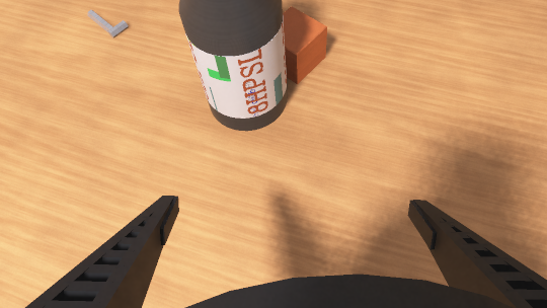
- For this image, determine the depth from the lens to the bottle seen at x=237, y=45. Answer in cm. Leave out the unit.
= 22.1
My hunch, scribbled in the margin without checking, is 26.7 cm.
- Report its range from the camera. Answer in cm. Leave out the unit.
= 22.1
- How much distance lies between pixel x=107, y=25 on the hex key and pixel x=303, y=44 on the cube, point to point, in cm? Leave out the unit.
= 15.8
